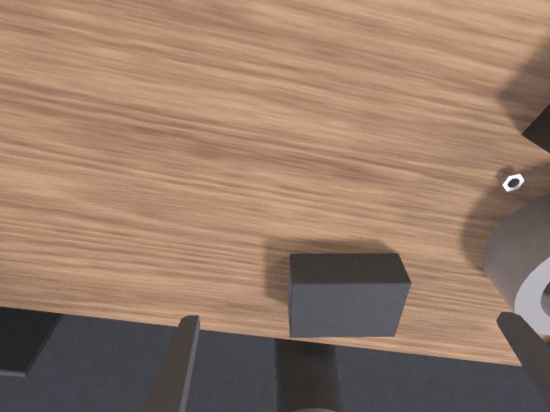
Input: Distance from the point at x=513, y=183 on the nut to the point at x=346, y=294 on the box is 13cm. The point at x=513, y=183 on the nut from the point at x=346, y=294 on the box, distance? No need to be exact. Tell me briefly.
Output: It comes to 13cm.
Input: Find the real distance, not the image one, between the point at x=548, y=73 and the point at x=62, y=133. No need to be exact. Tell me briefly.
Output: 28cm
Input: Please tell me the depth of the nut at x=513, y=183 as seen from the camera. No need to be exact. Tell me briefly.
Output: The camera is 23cm from the nut at x=513, y=183.
